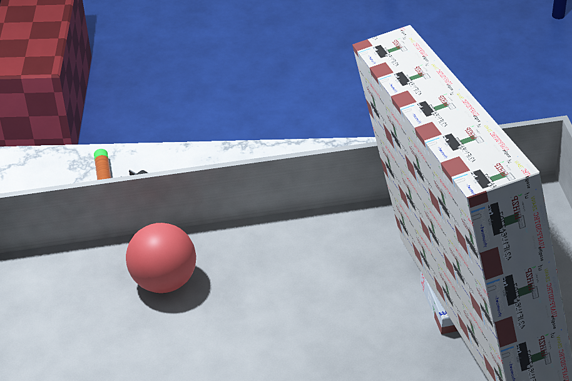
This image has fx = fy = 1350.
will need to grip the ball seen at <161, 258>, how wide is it ~0.065 m
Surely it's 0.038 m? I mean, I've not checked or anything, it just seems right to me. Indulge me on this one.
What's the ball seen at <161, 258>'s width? ~0.065 m
